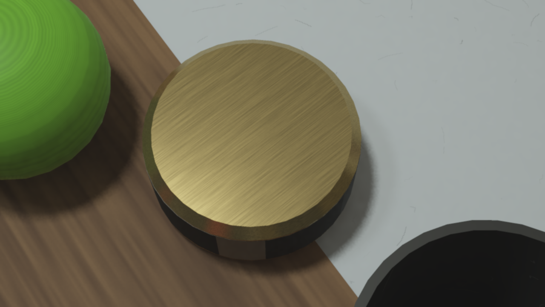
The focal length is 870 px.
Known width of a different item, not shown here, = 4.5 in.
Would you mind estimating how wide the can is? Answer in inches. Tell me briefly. The width across the can works out to 3.3 in.
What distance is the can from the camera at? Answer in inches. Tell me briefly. The distance between the lens and the can is 13 in.
